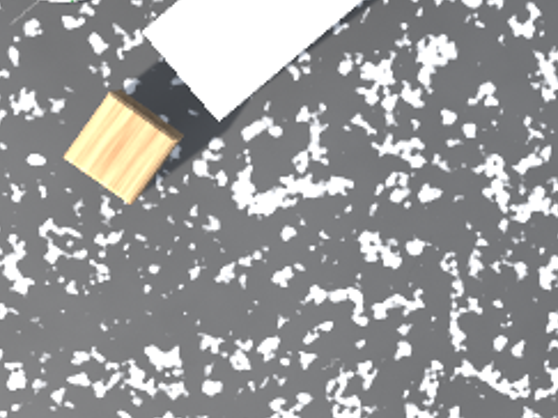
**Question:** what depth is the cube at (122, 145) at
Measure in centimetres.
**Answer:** 42.1 centimetres

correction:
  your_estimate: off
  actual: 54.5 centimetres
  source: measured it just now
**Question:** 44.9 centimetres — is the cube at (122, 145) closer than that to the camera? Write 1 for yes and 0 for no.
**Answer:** 0

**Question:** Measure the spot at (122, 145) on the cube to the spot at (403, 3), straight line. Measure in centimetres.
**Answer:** 17.4 centimetres

